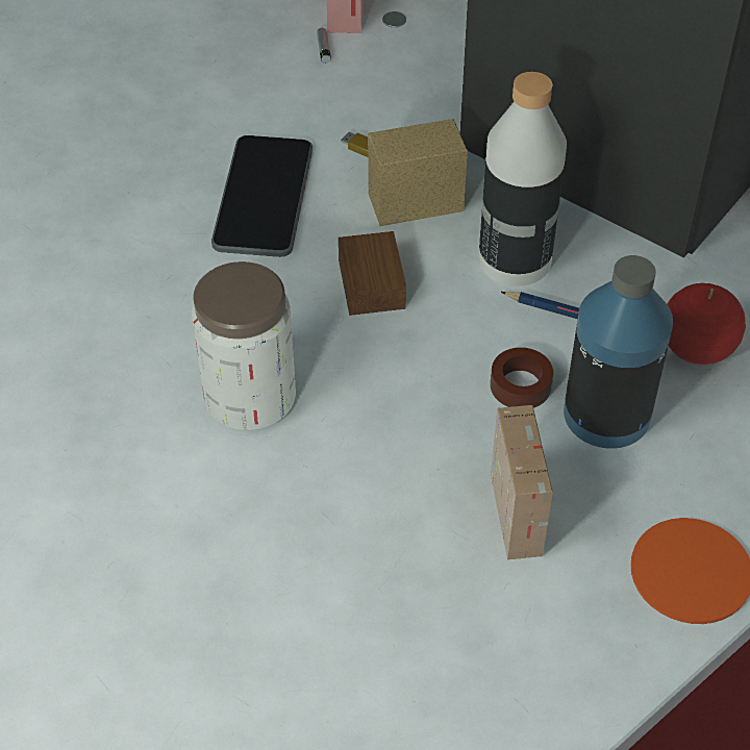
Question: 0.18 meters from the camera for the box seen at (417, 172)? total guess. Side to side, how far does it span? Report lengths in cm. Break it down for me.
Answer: Depth ≈ 129.3 cm
Endpoints: (368, 180), (466, 164)
Apparent size = √((466 − 368)² + (180 − 164)²) = 99 px
Focal length ≈ 1480 px
Real size = depth × apparent size / focal length = 129.3 × 99 / 1480 = 8.6 cm
